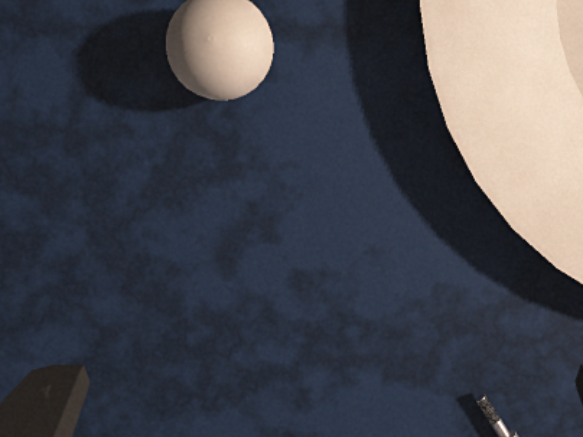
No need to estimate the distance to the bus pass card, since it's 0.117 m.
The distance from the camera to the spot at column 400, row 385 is 0.278 m.
